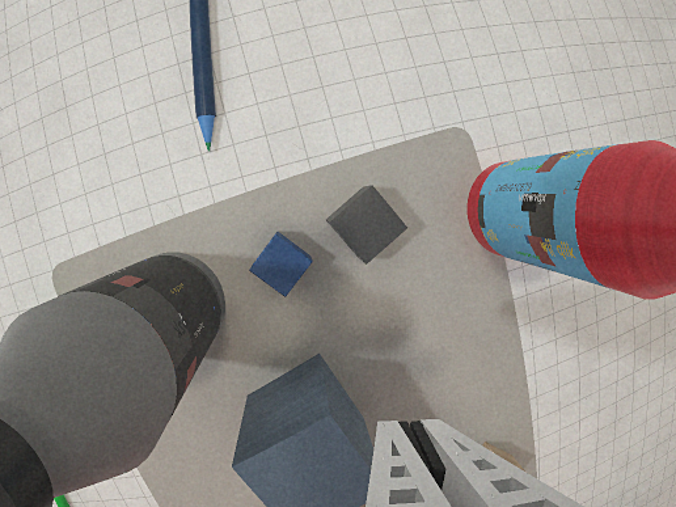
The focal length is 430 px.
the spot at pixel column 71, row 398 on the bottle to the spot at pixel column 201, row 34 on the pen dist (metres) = 0.19
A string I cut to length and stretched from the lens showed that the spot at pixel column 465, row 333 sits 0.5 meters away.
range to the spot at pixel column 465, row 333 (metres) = 0.5
